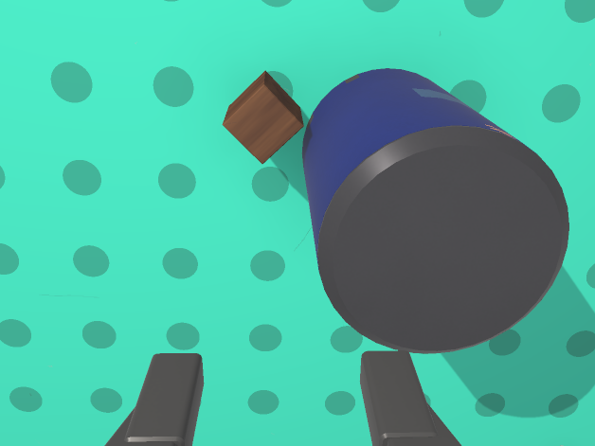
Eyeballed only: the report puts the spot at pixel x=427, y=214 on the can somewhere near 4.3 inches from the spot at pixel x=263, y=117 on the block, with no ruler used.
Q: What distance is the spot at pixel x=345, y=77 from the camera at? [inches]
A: 9.8 inches
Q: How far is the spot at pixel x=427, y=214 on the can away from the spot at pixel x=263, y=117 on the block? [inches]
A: 3.5 inches
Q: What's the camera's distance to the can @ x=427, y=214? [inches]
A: 6.2 inches
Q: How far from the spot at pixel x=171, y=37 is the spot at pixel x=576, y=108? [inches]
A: 7.3 inches
